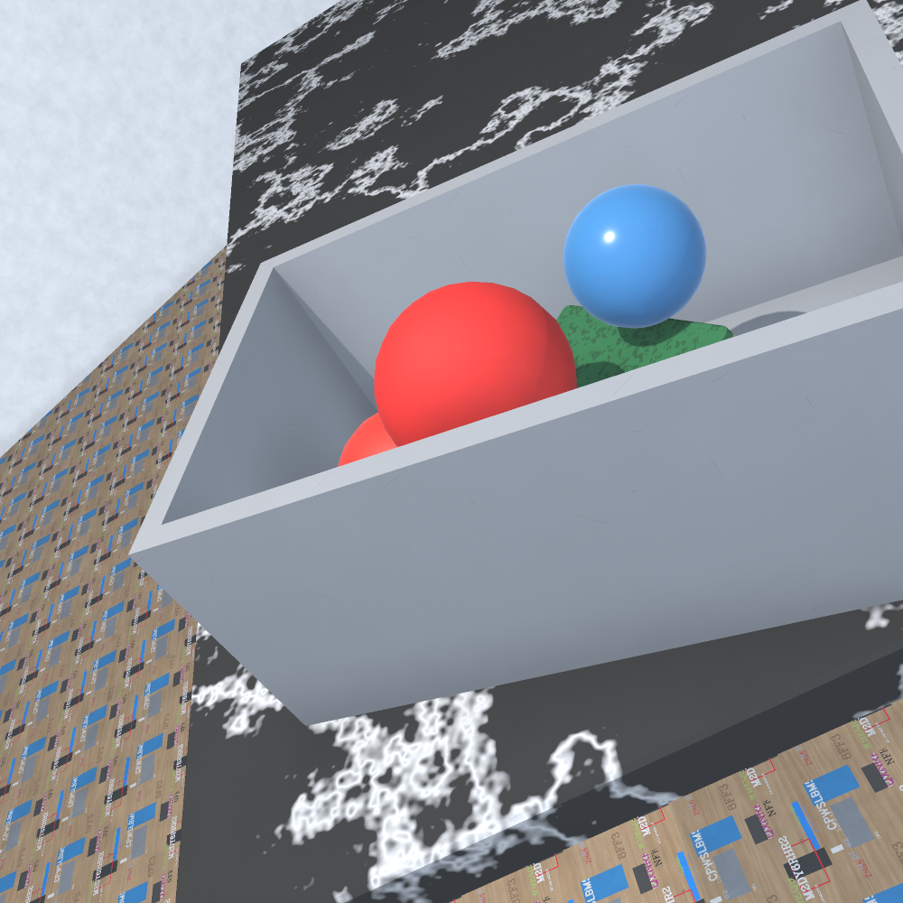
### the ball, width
0.055m

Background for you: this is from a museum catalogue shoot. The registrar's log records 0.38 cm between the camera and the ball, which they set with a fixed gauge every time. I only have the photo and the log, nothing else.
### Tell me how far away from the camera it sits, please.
That 0.38 cm doesn't fit this picture. I'd estimate 0.38m.

